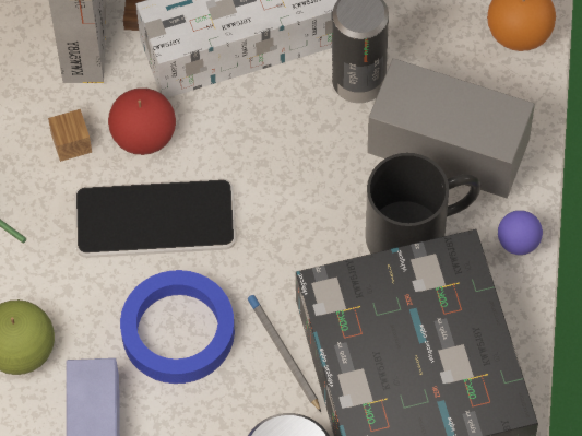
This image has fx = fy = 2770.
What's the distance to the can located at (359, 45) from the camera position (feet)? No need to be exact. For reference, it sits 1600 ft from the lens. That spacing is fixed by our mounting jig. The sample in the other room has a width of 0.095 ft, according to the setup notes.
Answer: I think there's been a mix-up: it looks like 9 ft, not 1600 ft.
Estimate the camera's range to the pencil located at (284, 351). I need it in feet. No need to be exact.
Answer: approximately 8 ft
